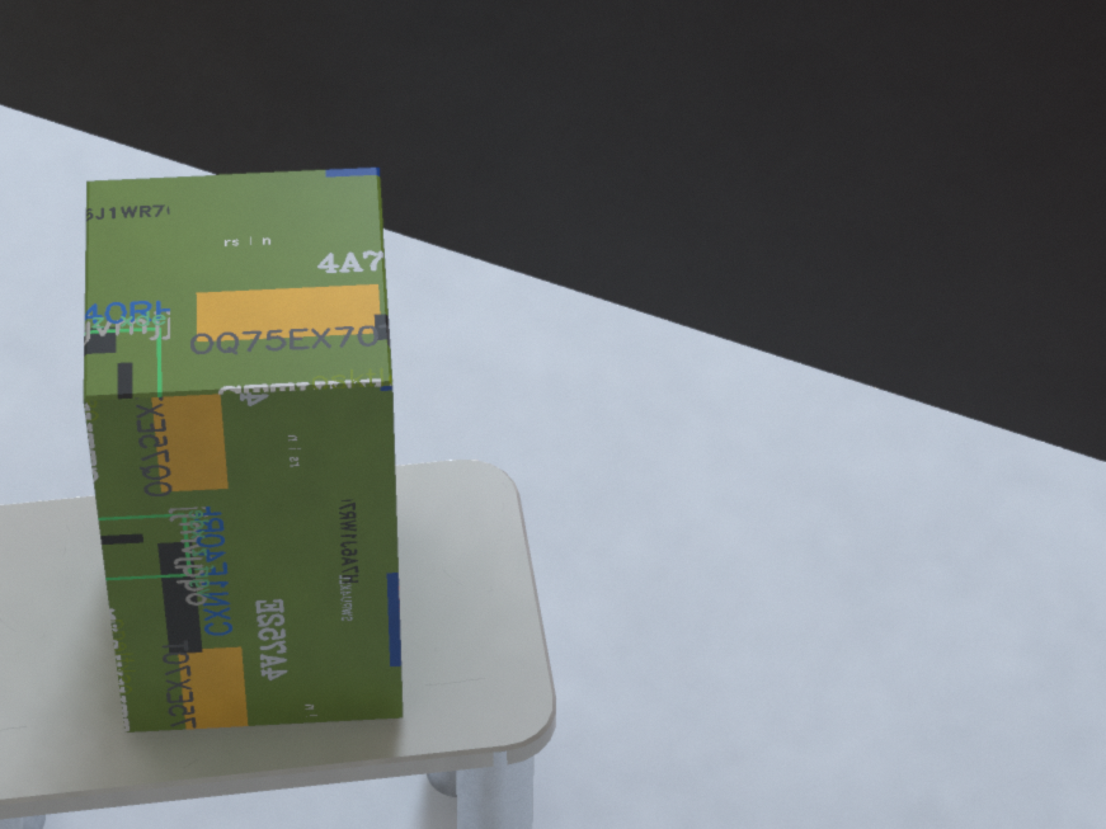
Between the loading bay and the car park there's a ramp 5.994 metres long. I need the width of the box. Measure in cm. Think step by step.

Distance ~ 83.1 cm
Endpoints: (90, 457), (394, 443)
Size in pixels = sqrt((394 - 90)**2 + (457 - 443)**2) = 304 px
Focal length ~ 3610 px
Real size = distance * size in pixels / focal length = 83.1 * 304 / 3610 = 7.0 cm
